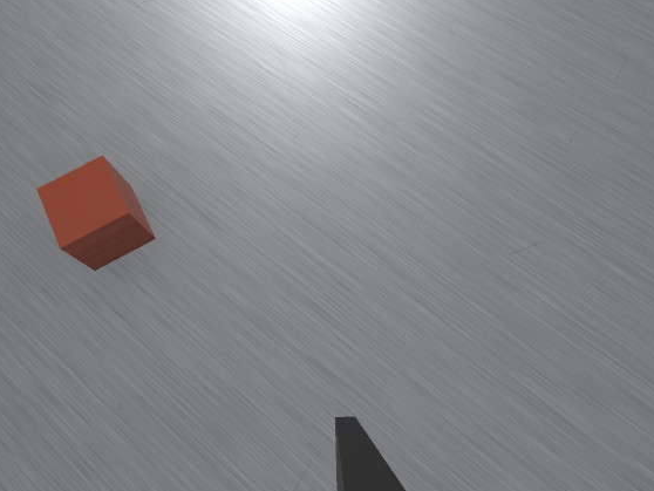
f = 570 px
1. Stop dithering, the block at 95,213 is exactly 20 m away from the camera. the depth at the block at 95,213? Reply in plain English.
About 20.2 centimetres, going by the photo. Is 20 m a typo?
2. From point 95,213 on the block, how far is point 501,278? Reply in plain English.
It's about 15.1 centimetres.
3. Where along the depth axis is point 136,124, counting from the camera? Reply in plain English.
About 24.6 centimetres from the camera.
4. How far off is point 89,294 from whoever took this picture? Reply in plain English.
I'd say 22.1 centimetres.
